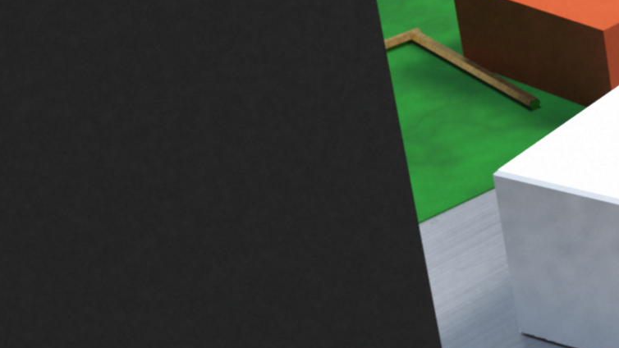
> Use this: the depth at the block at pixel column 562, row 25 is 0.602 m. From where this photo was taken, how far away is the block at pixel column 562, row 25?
The block at pixel column 562, row 25 has a depth from the camera of 0.602 m.
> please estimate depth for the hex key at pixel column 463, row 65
Measured from the camera, the hex key at pixel column 463, row 65 is 0.642 m away.
